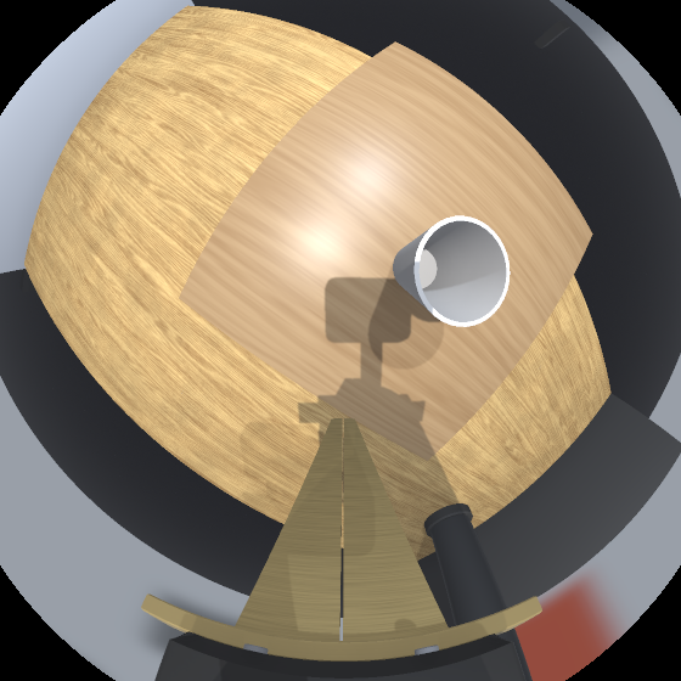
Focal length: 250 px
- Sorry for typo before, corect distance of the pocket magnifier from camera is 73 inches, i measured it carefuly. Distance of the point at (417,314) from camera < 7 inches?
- no
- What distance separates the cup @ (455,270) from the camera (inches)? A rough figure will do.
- 8 inches
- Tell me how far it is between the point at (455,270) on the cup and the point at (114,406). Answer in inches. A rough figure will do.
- 85 inches
